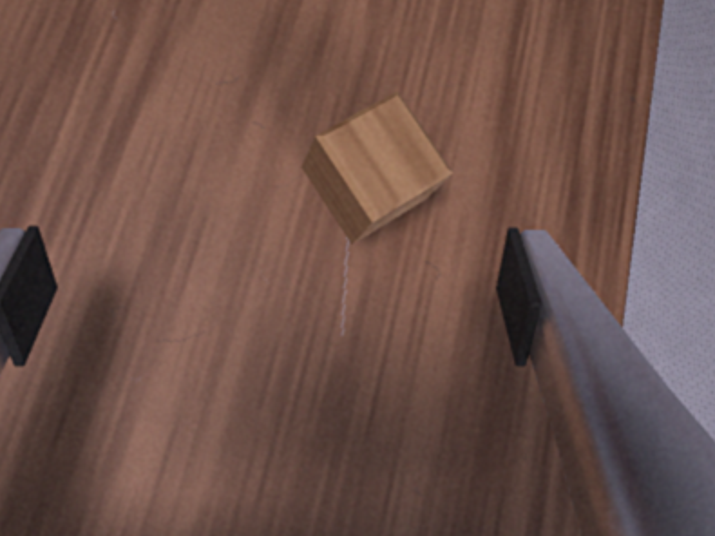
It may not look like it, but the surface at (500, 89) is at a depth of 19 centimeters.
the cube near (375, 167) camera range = 15.3 centimeters
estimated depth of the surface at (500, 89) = 19 centimeters
